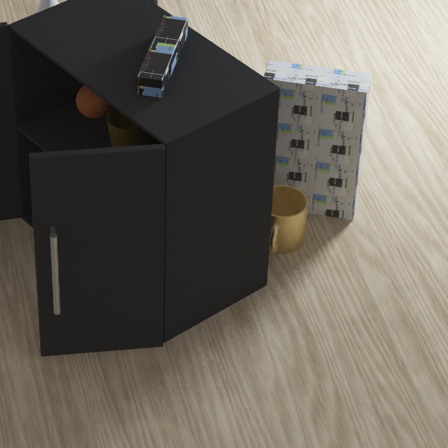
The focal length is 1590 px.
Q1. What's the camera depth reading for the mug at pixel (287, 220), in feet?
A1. 9.1 feet.

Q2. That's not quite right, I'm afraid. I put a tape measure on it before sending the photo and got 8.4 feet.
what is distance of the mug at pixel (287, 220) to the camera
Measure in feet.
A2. 8.4 feet.

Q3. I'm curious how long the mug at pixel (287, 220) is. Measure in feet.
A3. 0.4 feet.

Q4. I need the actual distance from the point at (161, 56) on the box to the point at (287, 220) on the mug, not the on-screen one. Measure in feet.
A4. 1.3 feet.

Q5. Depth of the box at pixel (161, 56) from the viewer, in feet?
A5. 7.6 feet.

